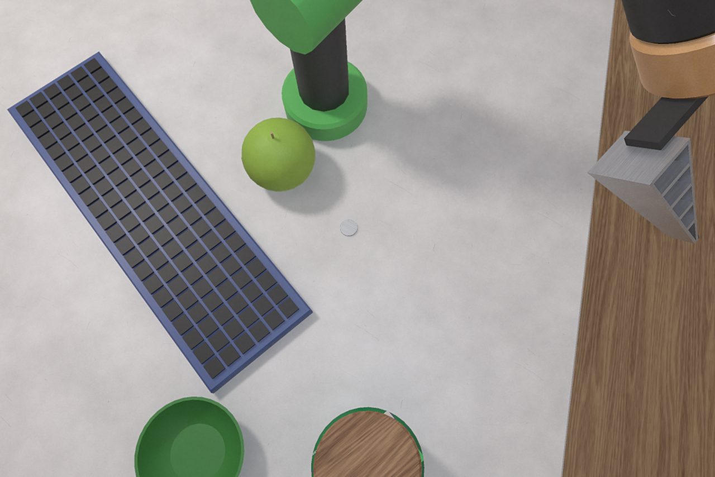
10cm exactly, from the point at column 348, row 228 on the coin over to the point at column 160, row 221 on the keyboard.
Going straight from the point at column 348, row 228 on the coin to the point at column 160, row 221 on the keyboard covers 10cm.
